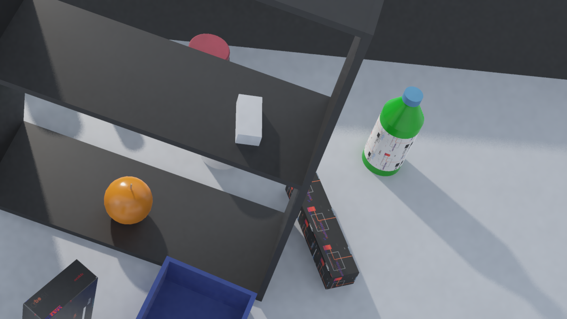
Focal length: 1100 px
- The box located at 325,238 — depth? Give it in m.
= 1.65
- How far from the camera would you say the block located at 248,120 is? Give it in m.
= 1.39
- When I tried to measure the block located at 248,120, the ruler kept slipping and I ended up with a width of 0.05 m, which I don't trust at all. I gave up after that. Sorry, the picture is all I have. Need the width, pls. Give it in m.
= 0.03
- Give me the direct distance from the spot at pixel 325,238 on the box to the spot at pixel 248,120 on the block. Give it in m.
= 0.33
